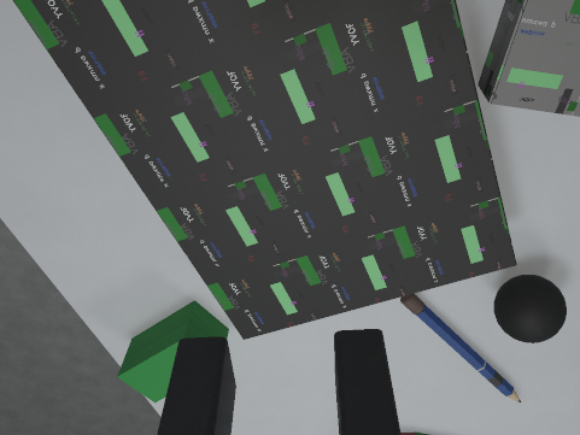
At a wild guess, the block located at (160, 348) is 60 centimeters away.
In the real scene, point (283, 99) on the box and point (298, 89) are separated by 0.8 centimeters, point to point.
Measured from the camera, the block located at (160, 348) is 35.5 centimeters away.
